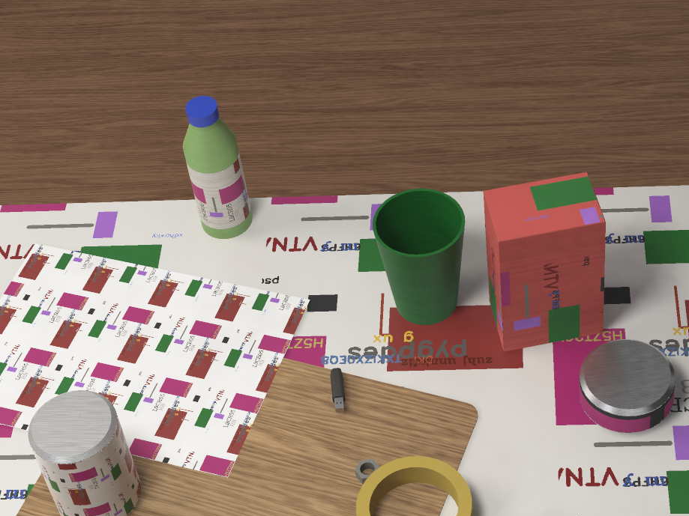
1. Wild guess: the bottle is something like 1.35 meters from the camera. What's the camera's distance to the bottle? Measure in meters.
roughly 1.55 meters
